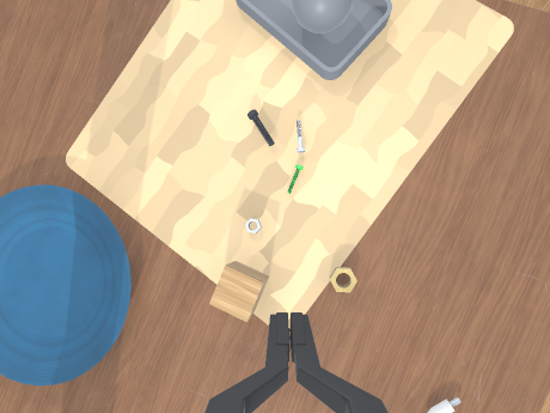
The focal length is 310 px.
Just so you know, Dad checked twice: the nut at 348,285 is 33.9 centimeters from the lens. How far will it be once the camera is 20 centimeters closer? 13.9 centimeters
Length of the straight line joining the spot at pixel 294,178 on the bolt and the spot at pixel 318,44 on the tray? 16.1 centimeters
